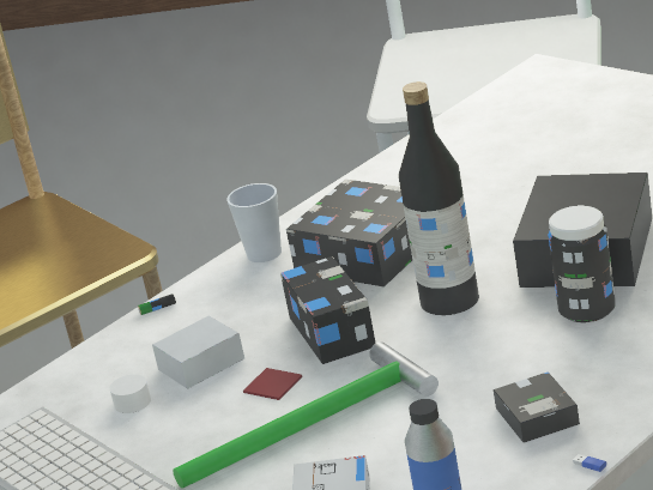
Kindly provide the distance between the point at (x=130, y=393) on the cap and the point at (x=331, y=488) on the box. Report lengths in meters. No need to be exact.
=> 0.4 m
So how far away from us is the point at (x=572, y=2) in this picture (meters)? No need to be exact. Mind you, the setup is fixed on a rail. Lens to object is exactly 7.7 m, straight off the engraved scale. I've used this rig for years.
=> 7.7 m
